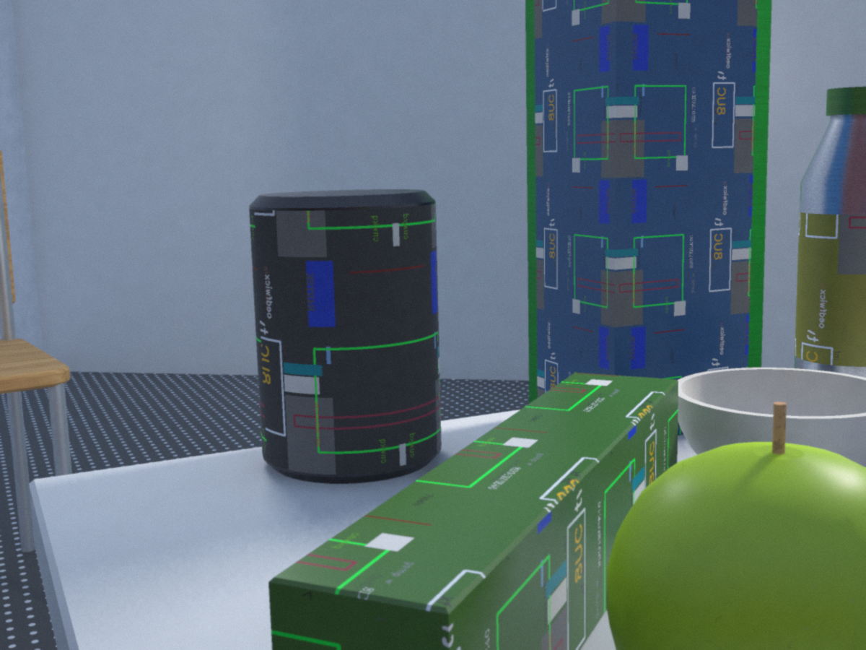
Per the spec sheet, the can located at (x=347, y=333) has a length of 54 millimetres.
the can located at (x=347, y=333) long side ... 54 millimetres
